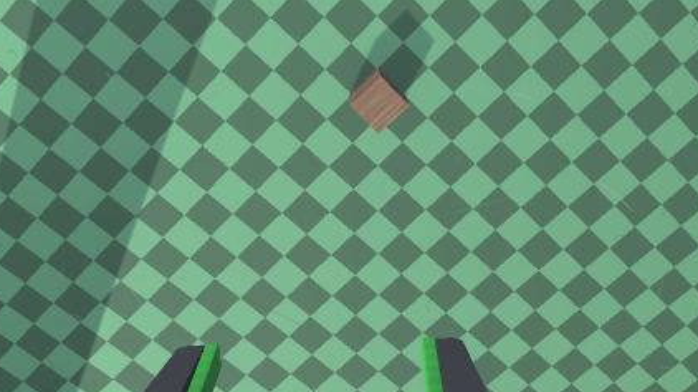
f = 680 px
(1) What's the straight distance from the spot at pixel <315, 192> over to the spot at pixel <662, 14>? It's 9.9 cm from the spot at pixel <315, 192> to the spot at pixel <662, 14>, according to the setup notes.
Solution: It comes to 9.9 cm.
